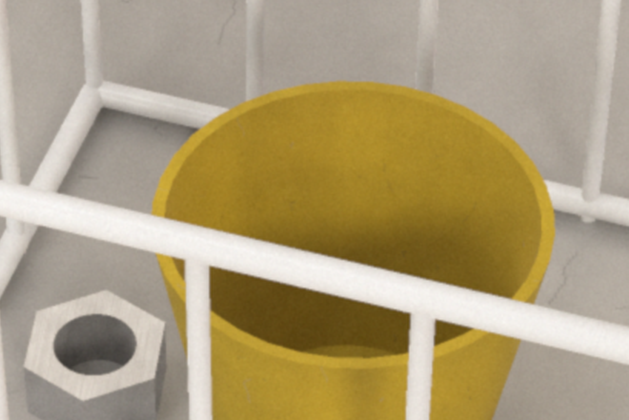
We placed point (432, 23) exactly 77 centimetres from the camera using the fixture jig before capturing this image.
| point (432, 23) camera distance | 77 centimetres. |
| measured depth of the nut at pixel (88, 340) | 75.9 centimetres. |
